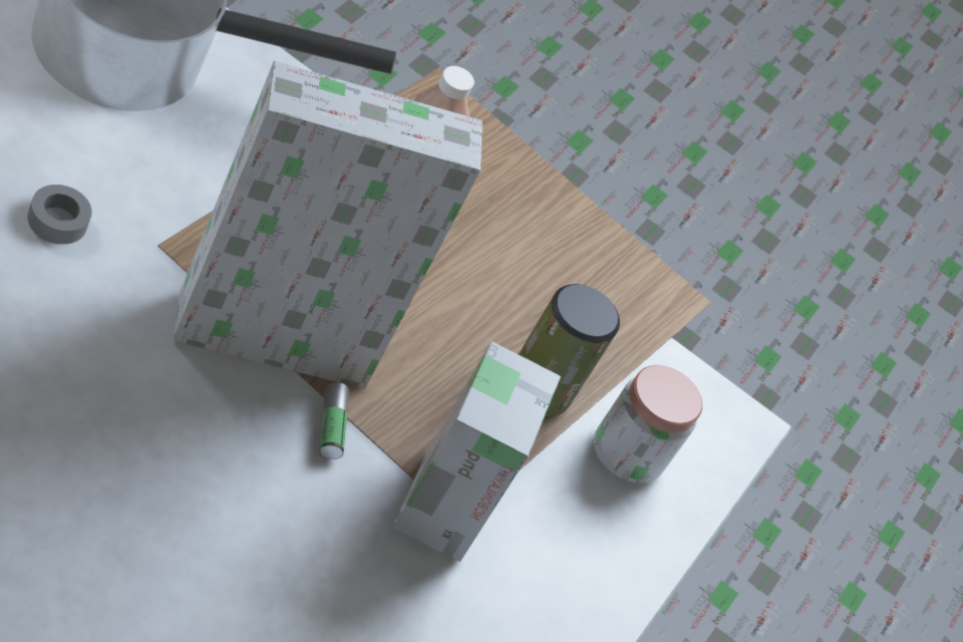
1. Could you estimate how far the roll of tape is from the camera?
Approximately 1.94 m.
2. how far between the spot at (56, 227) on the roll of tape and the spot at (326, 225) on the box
Just about 0.28 m.
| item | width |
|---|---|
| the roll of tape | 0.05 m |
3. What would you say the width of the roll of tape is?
0.05 m
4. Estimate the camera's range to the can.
Depth: 1.82 m.
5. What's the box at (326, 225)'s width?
0.17 m wide.
